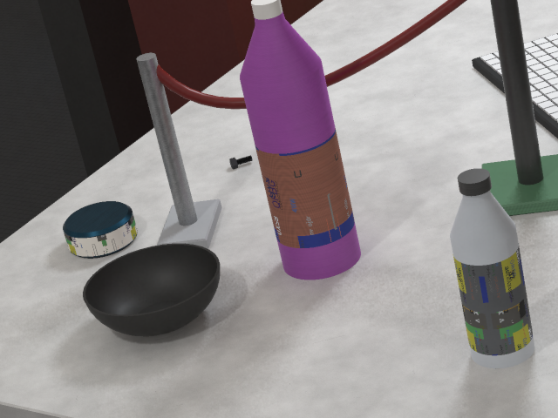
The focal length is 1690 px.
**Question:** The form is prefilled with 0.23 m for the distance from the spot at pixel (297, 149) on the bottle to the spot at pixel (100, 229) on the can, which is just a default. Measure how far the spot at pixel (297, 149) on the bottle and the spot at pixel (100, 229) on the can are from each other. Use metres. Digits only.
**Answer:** 0.32

